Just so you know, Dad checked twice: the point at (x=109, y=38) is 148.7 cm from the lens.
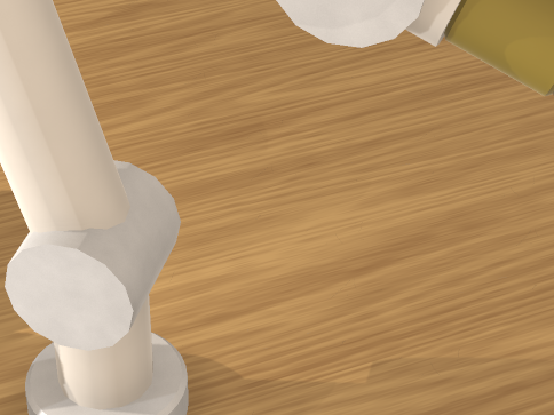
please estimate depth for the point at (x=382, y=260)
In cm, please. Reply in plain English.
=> The camera is separated from the point at (x=382, y=260) by 120.2 cm.
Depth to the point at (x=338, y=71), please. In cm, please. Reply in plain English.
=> The distance from the camera to the point at (x=338, y=71) is 143.8 cm.
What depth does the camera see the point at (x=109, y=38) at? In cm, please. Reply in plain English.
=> The point at (x=109, y=38) sits 148.7 cm from the camera.
